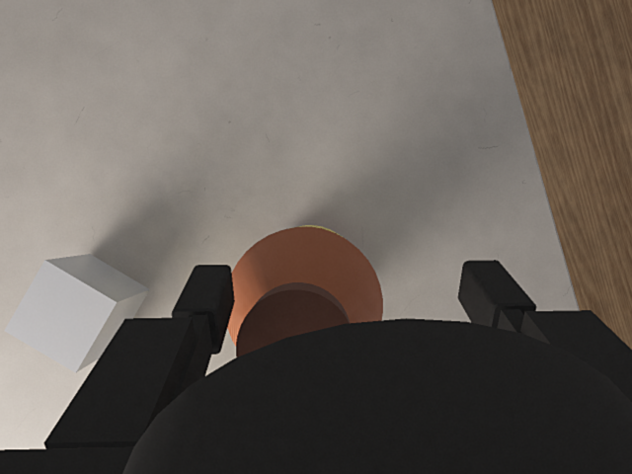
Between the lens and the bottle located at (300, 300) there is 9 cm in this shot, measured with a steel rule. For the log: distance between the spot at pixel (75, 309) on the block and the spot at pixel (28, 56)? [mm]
148
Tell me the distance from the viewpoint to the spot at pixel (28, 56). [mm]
239
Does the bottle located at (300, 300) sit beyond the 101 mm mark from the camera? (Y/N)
N.
